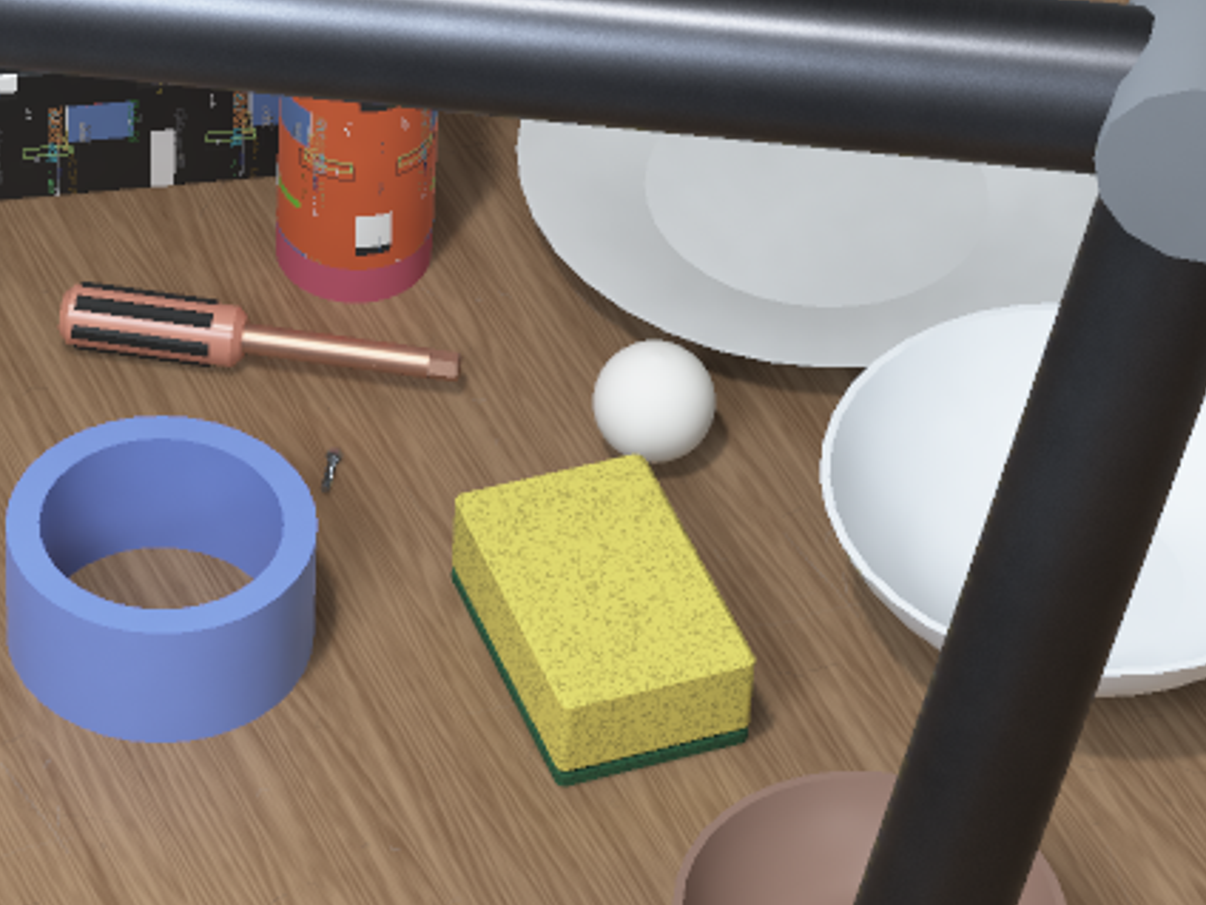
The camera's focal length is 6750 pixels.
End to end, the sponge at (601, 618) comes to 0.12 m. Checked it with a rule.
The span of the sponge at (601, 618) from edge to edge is 0.08 m.
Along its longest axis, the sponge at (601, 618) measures 0.12 m.
